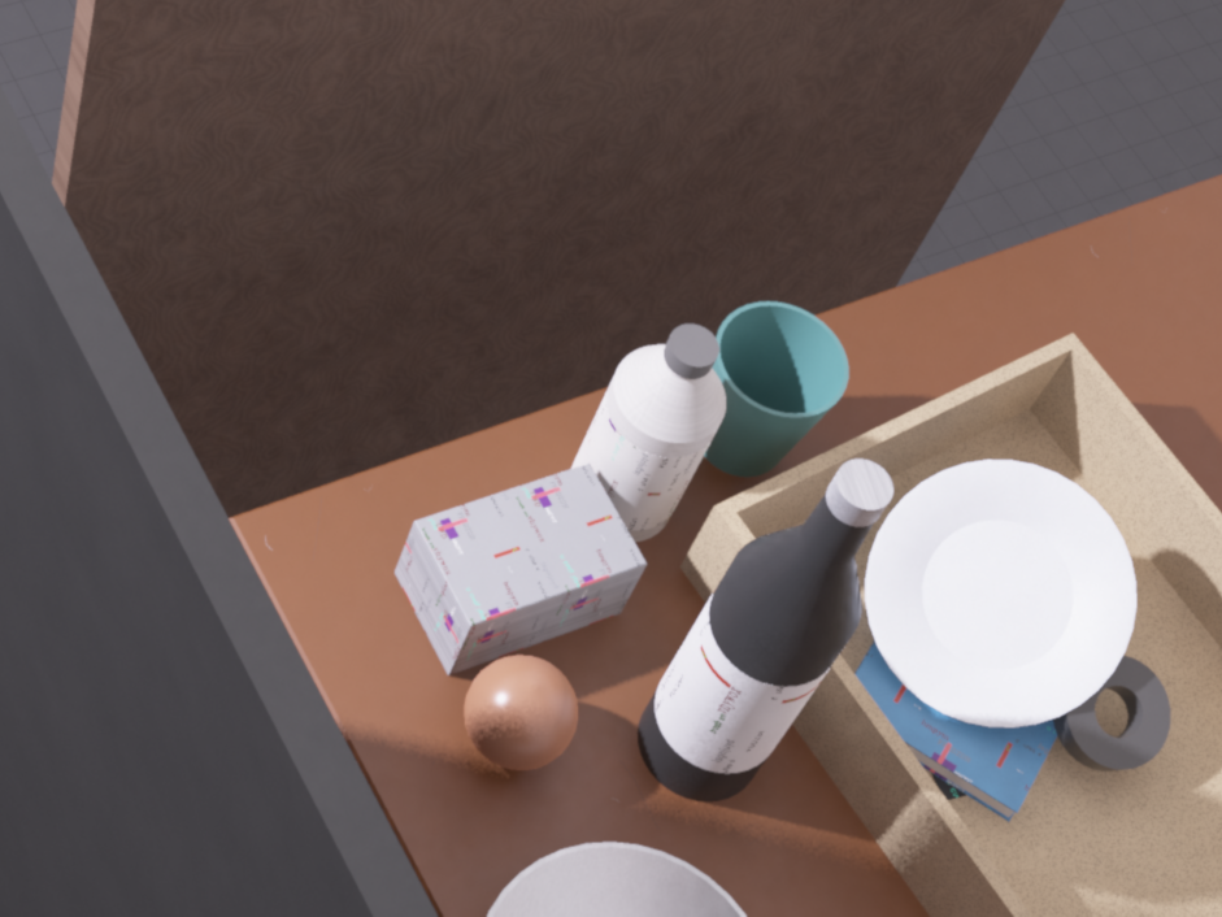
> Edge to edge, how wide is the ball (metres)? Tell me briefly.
roughly 0.06 m
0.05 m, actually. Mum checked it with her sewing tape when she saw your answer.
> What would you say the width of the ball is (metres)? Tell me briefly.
From what you told me, 0.05 m.
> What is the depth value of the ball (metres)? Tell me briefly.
The depth is 1.19 m.
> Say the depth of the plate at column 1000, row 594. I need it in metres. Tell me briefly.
The camera is 1.29 m from the plate at column 1000, row 594.
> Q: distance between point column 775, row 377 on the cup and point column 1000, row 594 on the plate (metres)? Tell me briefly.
0.16 m
